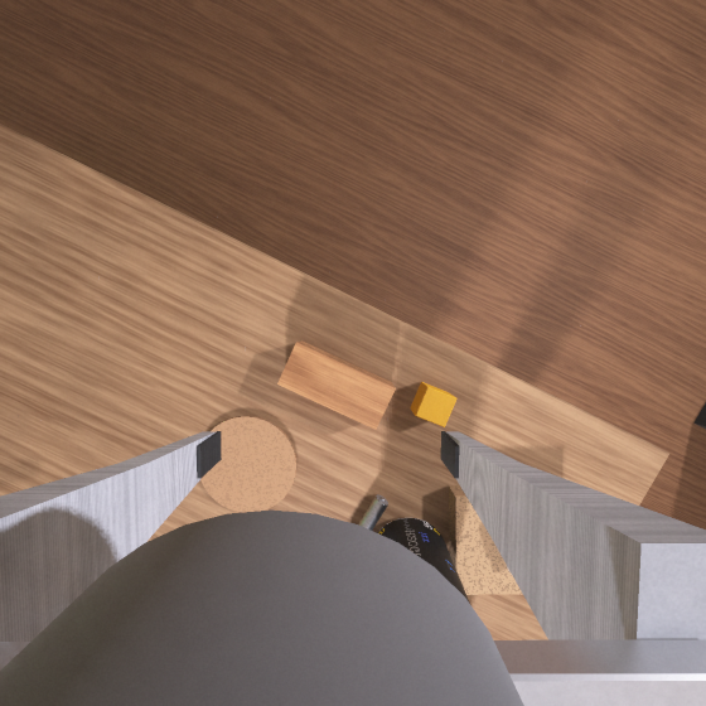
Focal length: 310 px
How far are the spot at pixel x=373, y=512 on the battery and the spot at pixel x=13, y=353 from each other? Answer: ~37.5 cm.
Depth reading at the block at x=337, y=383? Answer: ~26.1 cm.
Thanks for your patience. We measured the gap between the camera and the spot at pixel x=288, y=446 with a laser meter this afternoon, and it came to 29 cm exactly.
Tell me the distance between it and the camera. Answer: 29 cm.
